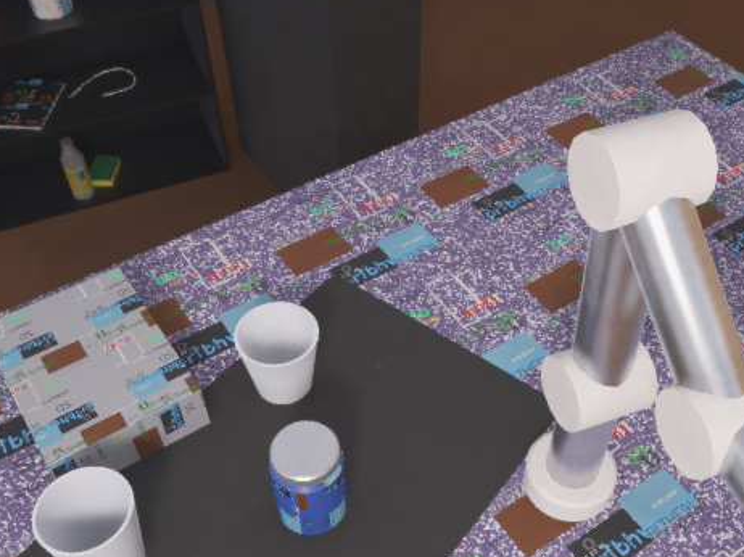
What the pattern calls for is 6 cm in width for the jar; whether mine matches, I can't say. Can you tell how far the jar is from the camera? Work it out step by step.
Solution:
True size ≈ 6.6 cm
Opposite edges: (272, 480), (344, 474)
Size in pixels = √((344 - 272)² + (480 - 474)²) = 72 px
Focal length ≈ 860 px
Distance = focal length × true size / size in pixels = 860 × 6.6 / 72 = 78.8 cm
